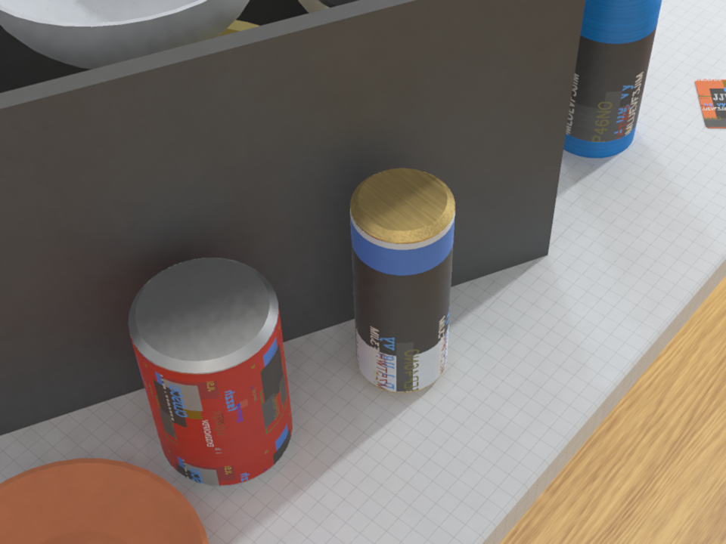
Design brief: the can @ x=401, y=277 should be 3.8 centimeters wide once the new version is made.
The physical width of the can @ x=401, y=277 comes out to 5.1 centimeters.
